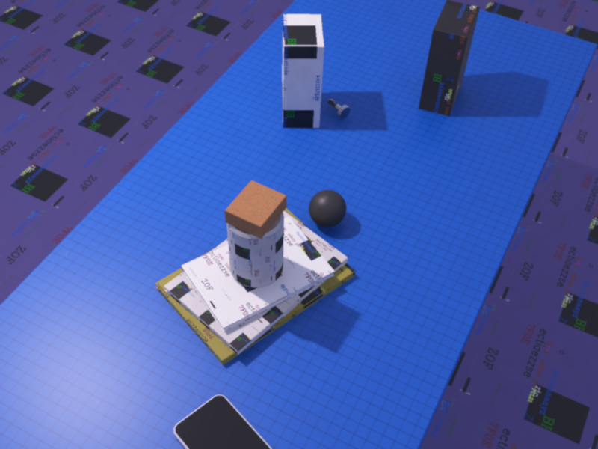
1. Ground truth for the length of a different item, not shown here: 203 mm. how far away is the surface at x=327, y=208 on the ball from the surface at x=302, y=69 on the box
244 mm
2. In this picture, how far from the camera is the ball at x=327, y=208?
1100 mm
